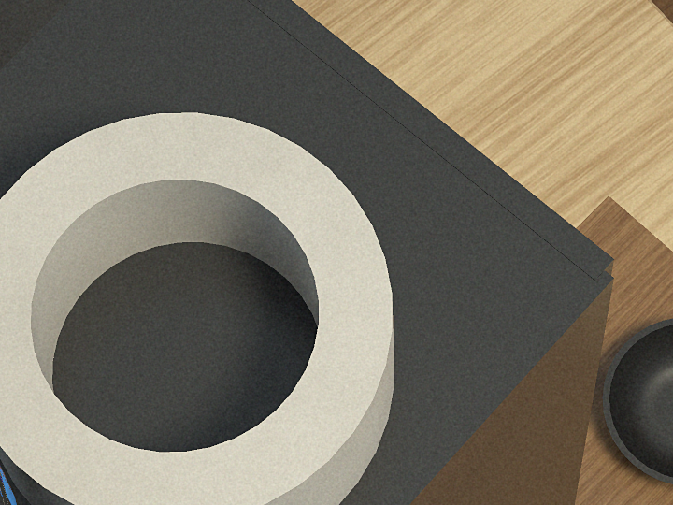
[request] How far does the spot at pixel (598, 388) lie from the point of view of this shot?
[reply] approximately 53 inches
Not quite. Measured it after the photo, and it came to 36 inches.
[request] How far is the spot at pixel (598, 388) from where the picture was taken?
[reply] 36 inches
